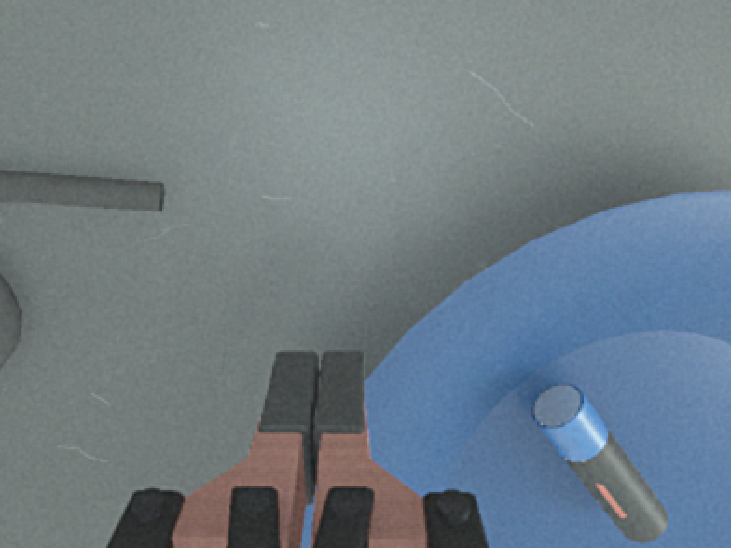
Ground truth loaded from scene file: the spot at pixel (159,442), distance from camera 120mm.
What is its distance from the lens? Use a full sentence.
The distance between the lens and the spot at pixel (159,442) is 120mm.
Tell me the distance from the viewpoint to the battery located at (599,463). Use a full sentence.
The z-distance from the camera to the battery located at (599,463) is 121mm.
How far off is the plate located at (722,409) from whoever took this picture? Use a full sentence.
In camera coordinates, the plate located at (722,409) has a depth of 136mm.
